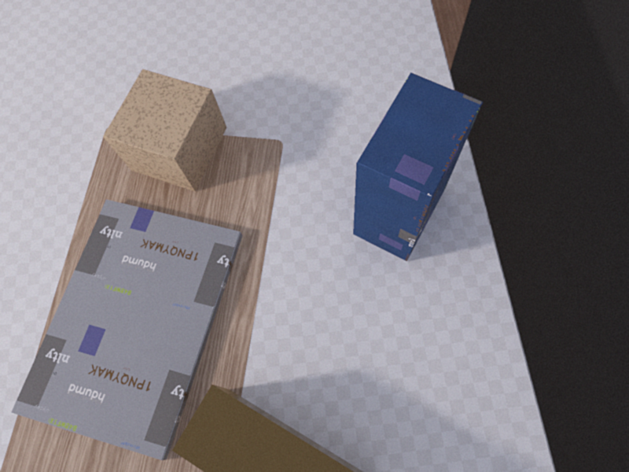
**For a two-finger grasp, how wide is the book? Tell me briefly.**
Somewhere near 16 cm.

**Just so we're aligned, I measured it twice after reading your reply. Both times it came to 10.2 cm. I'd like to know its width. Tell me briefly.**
10.2 cm

